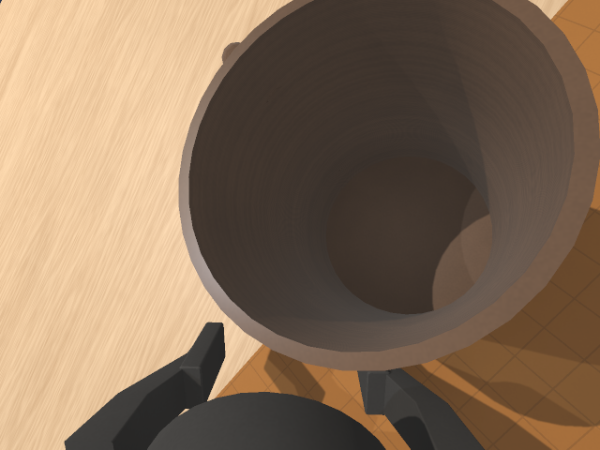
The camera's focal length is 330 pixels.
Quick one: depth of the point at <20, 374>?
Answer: Maybe 0.252 m.
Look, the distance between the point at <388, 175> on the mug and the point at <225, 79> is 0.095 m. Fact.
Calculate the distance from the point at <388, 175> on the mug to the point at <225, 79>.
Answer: That's given as 0.095 m.
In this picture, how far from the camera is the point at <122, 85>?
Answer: It's 0.25 m away.
